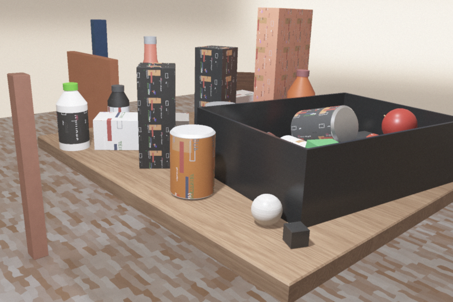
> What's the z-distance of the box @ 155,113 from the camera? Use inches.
roughly 32.3 inches
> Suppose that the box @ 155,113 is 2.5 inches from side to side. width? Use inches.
2.5 inches
